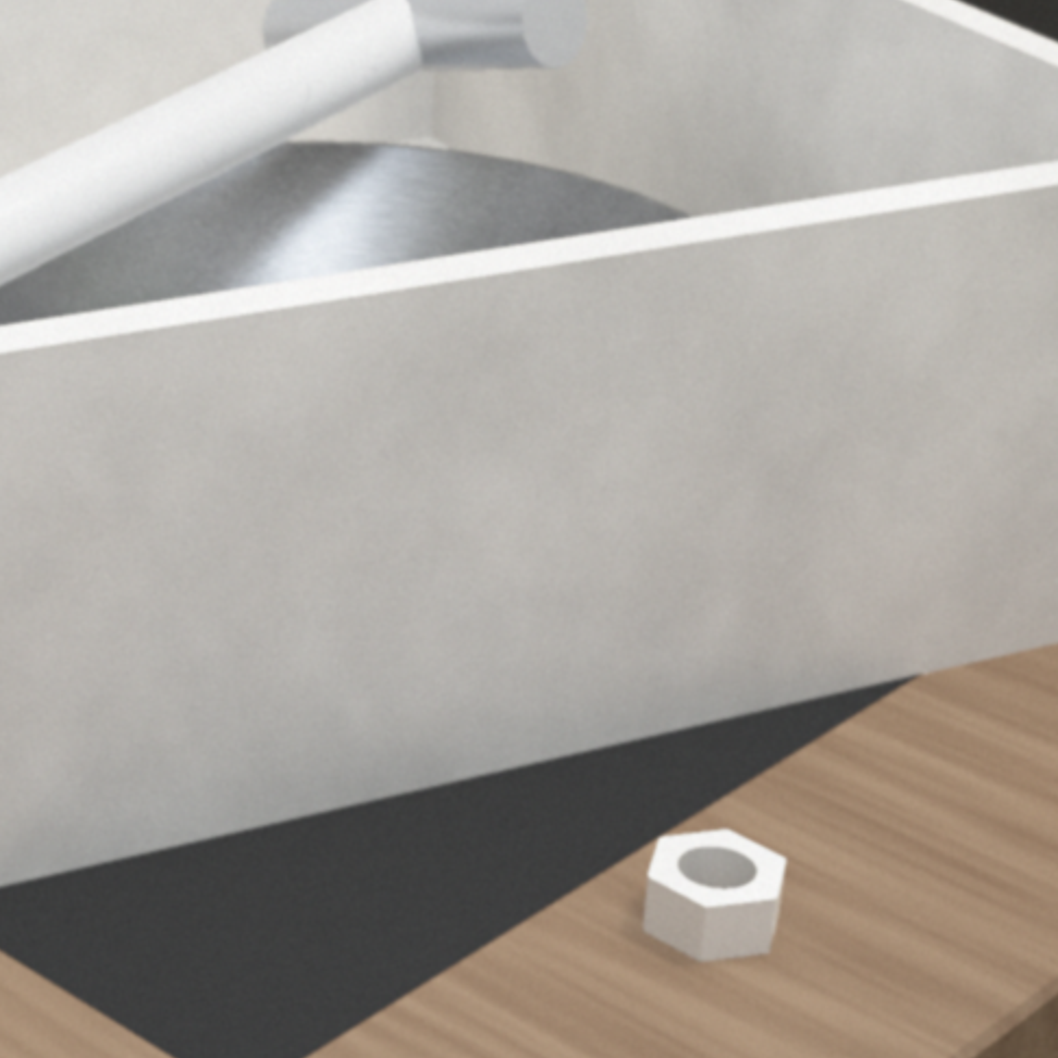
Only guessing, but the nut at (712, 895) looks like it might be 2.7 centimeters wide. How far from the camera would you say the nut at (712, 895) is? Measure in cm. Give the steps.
Physical span: about 2.6 cm
Edge pixels: (647, 887), (778, 903)
Span in pixels = sqrt((778 - 647)^2 + (903 - 887)^2) = 132 px
Focal length: about 2840 px
Distance from the camera = focal length * physical span / span in pixels = 2840 * 2.6 / 132 = 55.9 cm
